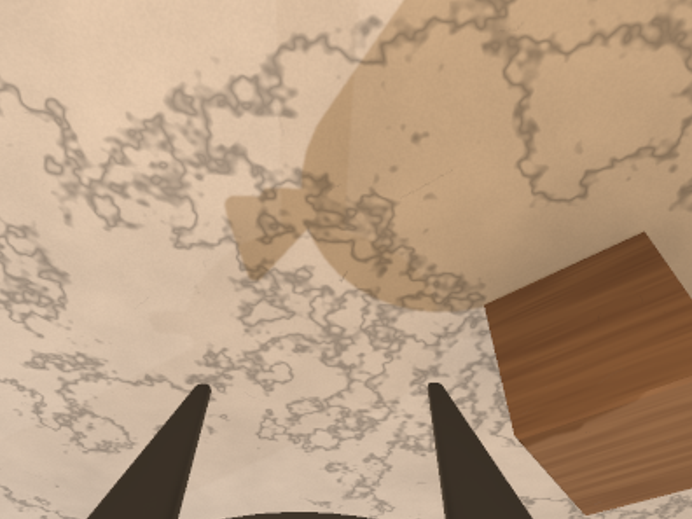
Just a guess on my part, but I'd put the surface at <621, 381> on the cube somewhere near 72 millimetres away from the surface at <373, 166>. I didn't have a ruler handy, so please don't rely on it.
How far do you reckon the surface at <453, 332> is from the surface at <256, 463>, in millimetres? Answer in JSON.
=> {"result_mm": 116}
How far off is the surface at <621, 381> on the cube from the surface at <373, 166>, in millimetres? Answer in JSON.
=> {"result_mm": 80}
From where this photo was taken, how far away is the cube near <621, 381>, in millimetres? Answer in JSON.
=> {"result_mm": 114}
